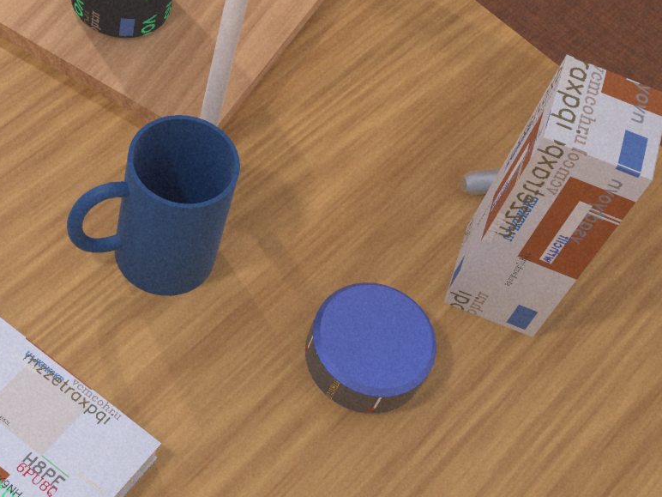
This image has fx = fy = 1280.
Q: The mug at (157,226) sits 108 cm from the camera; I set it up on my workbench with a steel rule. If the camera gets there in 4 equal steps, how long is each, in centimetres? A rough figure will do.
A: 27 cm
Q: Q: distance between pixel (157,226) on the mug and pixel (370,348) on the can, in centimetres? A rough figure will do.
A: 22 cm
